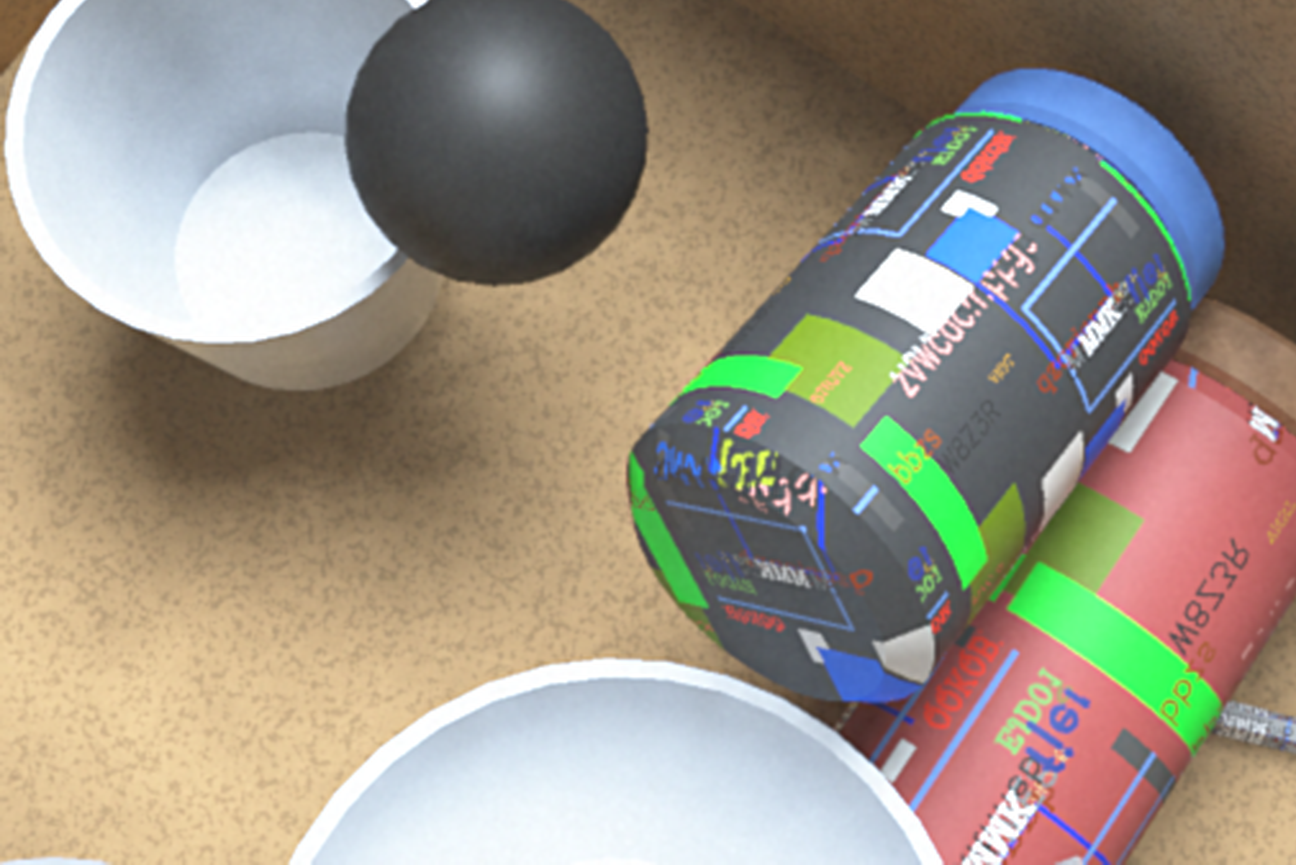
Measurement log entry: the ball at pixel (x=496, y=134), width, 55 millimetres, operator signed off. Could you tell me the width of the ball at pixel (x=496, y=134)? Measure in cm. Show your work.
True size: about 5.5 cm, as given
No estimate is needed, so the answer is 5.5 cm.
